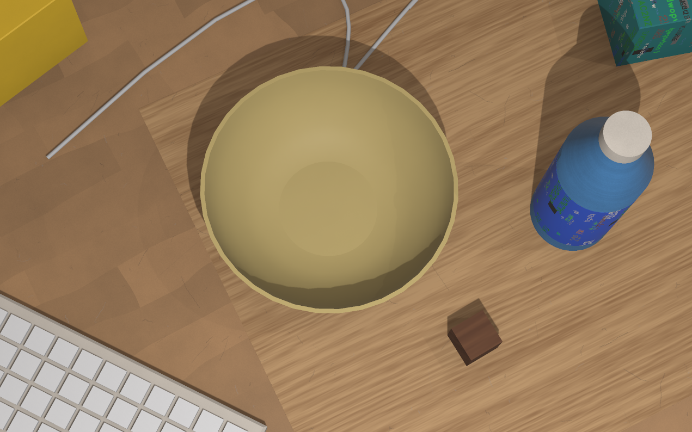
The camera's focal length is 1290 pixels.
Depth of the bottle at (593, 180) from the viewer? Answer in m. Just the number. 0.823
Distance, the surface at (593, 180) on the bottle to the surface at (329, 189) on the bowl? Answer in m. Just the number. 0.215
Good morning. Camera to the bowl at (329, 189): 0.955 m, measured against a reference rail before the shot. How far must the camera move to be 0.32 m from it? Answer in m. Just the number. 0.635
